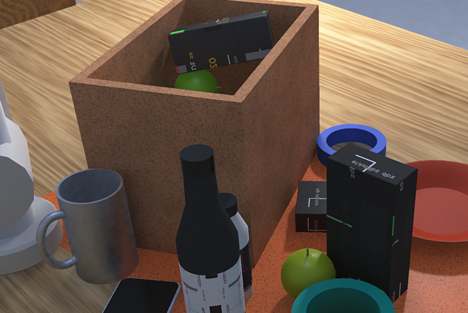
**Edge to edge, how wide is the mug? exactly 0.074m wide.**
0.074m

